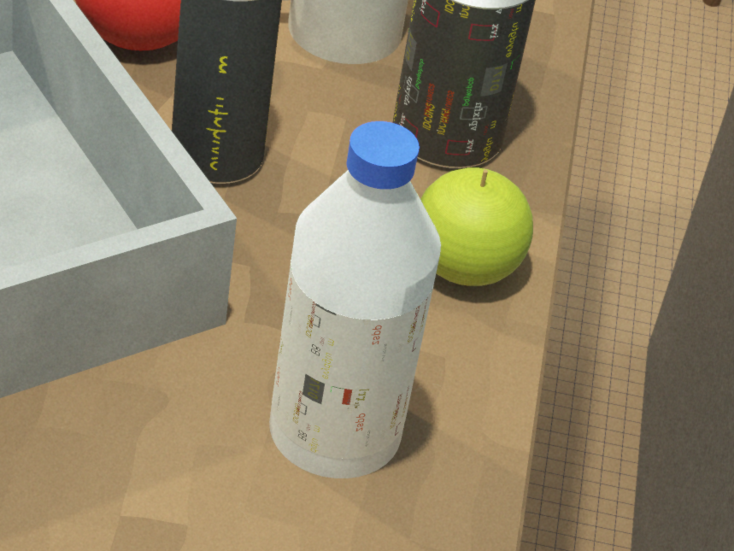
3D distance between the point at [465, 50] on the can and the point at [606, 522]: 47 inches
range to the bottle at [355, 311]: 33 inches
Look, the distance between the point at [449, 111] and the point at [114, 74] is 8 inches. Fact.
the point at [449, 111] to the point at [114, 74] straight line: 8 inches
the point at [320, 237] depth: 35 inches
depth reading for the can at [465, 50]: 43 inches
